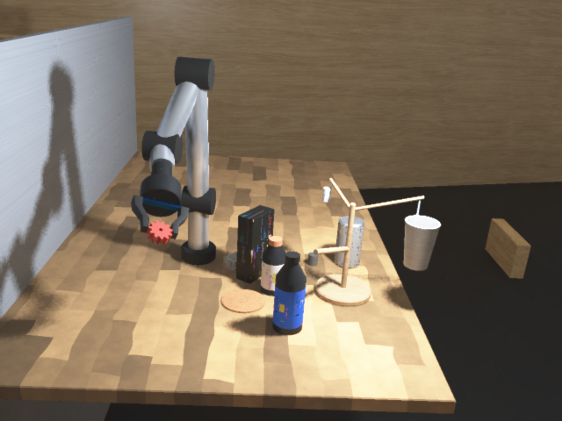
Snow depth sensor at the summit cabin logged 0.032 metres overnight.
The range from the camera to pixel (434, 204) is 4.269 metres.
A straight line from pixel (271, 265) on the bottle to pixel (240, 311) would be 0.126 metres long.
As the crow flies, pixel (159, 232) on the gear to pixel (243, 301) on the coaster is 0.293 metres.
